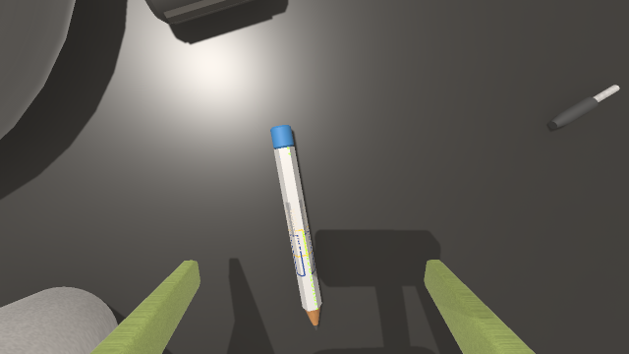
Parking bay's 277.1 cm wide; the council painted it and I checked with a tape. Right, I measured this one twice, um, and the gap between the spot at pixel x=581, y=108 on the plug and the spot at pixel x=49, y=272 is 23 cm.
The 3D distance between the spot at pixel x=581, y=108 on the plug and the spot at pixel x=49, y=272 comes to 23 cm.
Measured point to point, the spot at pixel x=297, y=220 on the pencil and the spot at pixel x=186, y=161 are 5.1 cm apart.
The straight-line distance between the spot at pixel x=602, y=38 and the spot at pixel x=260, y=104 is 15.4 cm.
